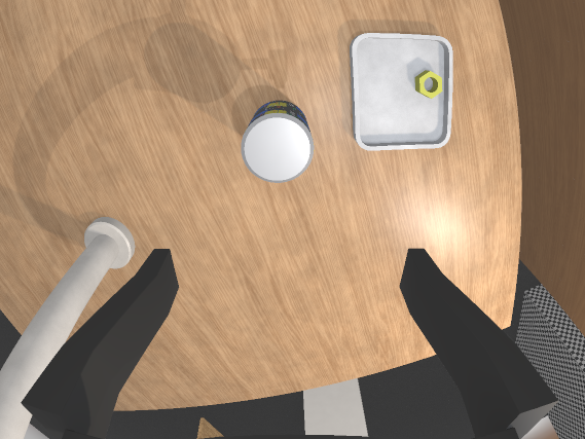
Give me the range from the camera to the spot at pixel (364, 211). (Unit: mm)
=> 485
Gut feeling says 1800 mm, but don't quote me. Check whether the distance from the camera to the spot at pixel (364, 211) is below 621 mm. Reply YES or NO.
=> YES
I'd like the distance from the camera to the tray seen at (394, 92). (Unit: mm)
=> 401
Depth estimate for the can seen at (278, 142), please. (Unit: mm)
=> 325
